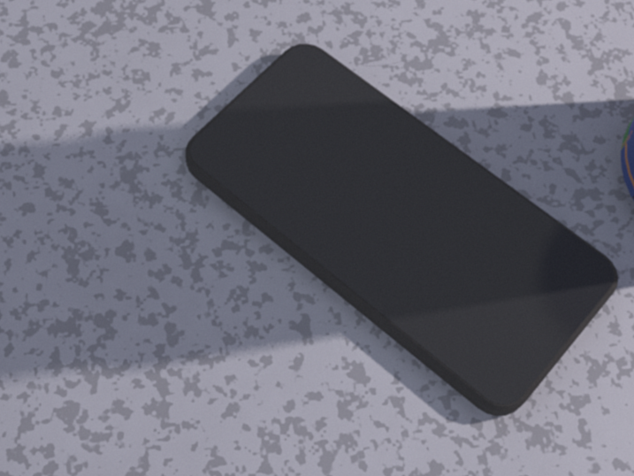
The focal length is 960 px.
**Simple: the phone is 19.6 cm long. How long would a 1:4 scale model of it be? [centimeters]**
That comes to 4.9cm.

